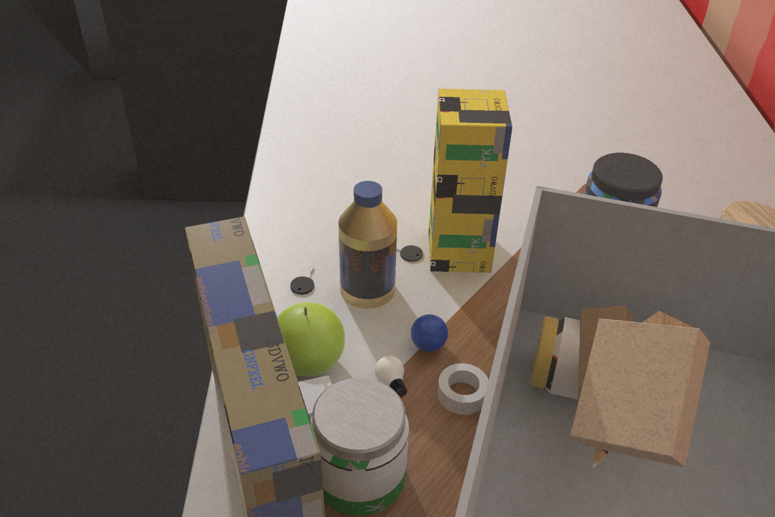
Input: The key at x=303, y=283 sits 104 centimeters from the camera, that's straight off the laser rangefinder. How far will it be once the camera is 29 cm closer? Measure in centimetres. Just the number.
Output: 75
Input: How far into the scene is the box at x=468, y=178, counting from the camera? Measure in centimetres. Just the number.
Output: 96.4
